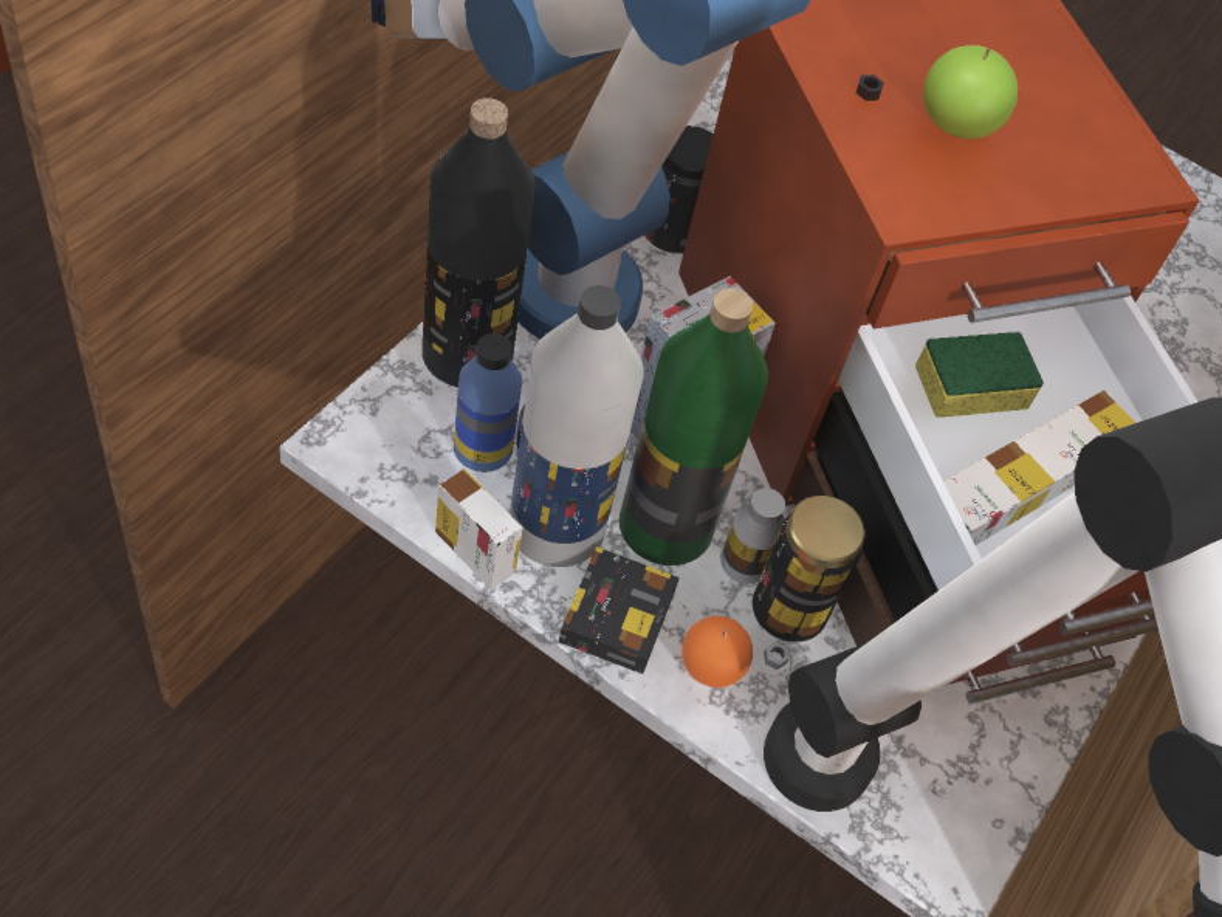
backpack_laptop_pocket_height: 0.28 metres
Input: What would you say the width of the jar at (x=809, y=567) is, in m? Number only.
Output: 0.07
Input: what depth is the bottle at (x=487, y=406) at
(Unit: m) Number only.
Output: 1.29
